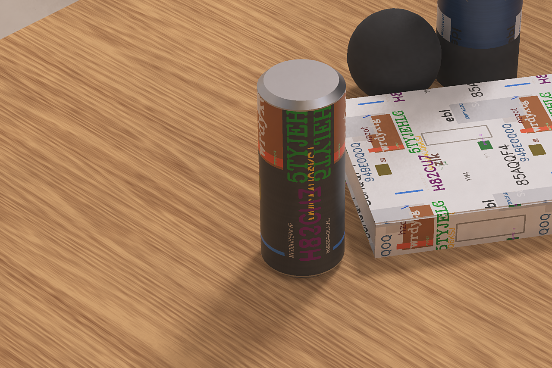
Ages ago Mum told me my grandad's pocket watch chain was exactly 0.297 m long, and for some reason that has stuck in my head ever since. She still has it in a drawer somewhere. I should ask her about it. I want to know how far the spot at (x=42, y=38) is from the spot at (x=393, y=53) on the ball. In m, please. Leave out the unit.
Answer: 0.285
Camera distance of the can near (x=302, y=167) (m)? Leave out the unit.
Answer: 1.088
